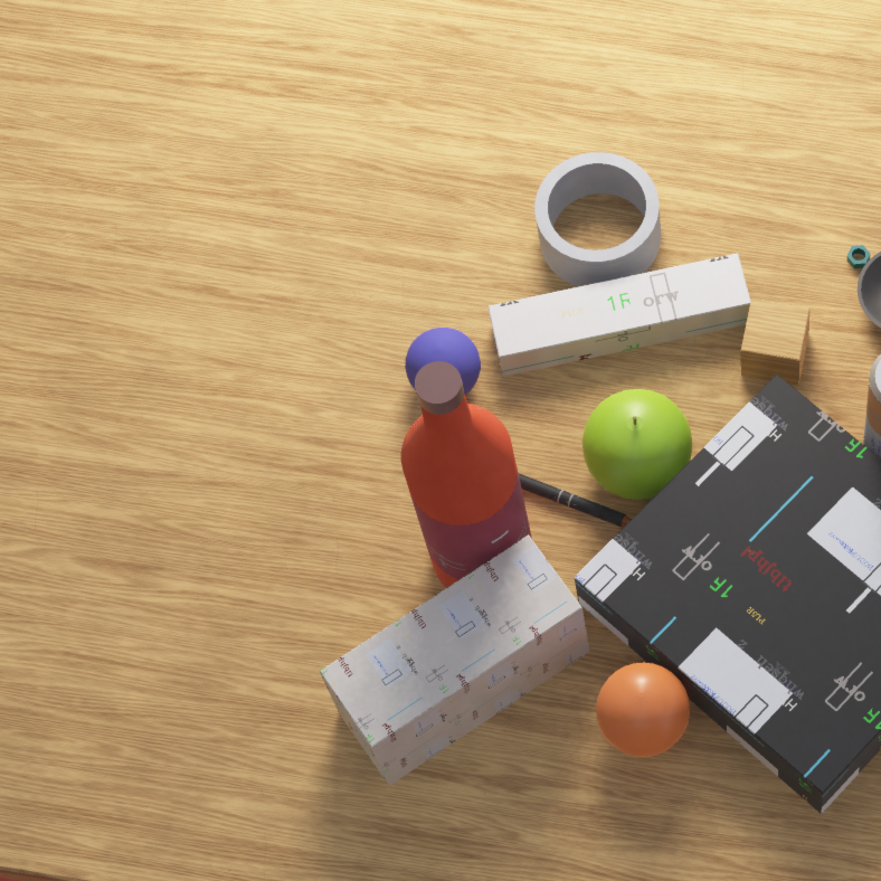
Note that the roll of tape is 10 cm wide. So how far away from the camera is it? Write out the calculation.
Actual span ≈ 10.0 cm (from the question)
Endpoints: (538, 229), (659, 203)
Span in the image = sqrt((659 - 538)^2 + (229 - 203)^2) = 124 px
Focal length ≈ 2660 px
Distance from the camera = focal length * actual span / span in the image = 2660 * 10.0 / 124 = 214.5 cm
